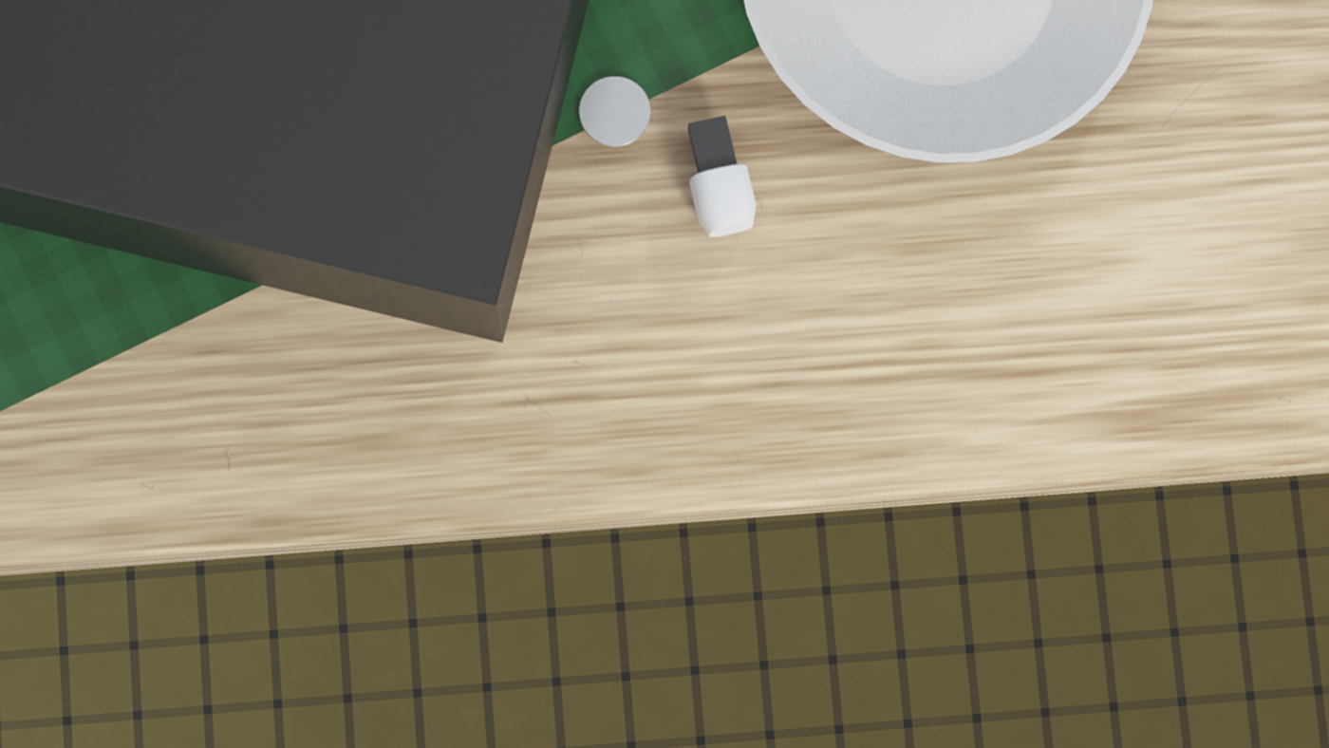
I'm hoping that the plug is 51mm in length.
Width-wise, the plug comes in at 20mm.
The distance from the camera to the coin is 916mm.
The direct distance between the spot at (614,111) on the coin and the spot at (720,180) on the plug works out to 48mm.
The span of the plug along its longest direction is 40mm.
